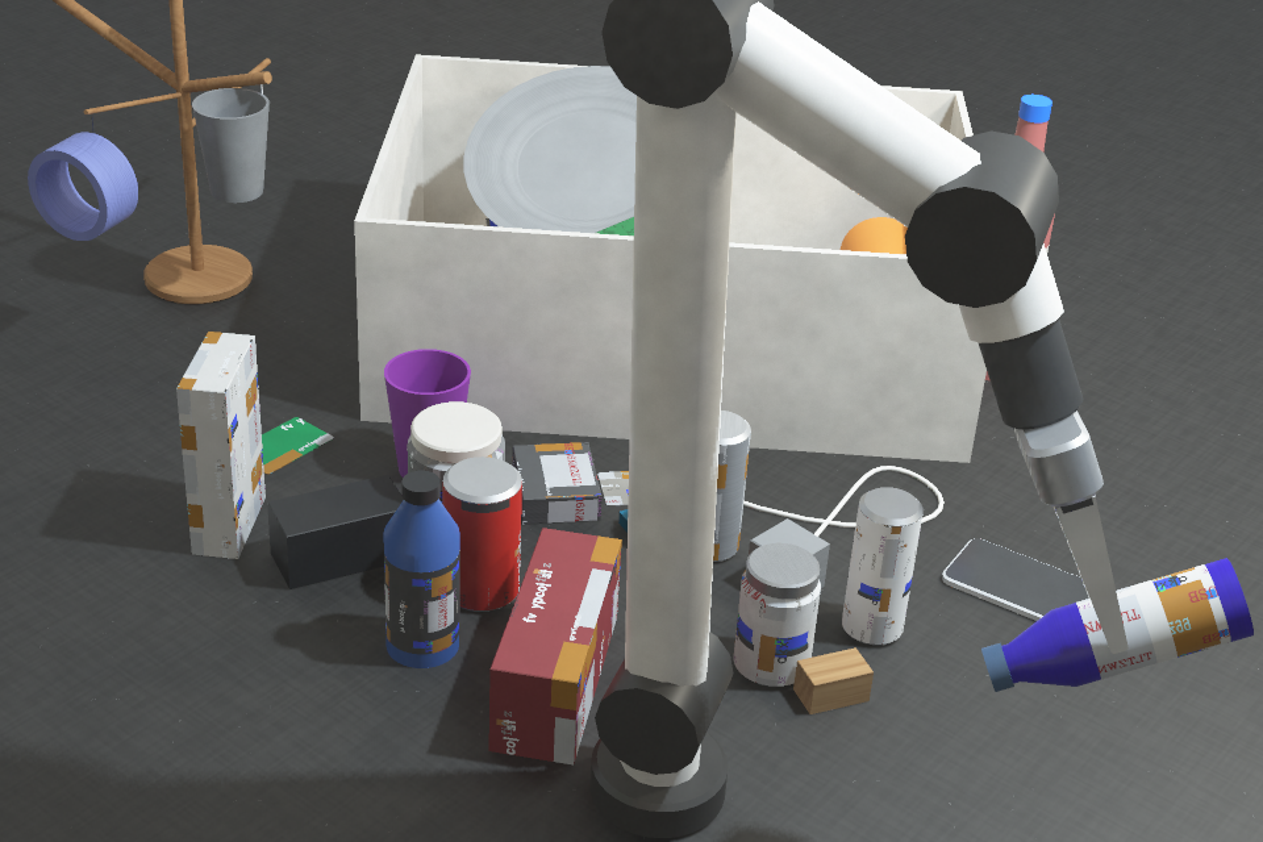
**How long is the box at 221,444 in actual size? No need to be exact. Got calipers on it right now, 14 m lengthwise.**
About 0.2 m, going by the photo. Is 14 m a typo?

